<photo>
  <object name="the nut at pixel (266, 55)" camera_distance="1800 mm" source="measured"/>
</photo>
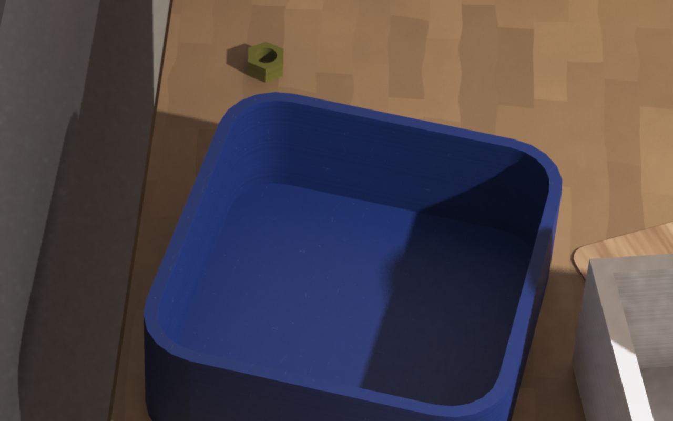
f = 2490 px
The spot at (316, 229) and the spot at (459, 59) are 206 mm apart.
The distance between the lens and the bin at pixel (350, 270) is 1661 mm.
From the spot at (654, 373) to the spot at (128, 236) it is 808 mm.
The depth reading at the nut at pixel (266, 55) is 1800 mm.
